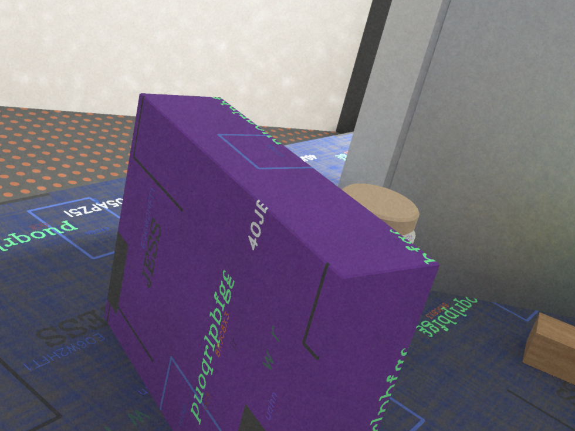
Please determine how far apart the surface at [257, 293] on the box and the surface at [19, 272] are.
268 mm.
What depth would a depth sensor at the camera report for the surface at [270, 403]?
326 mm.
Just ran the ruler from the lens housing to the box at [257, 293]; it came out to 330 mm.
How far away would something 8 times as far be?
2640 mm.
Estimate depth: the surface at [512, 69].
562 mm.
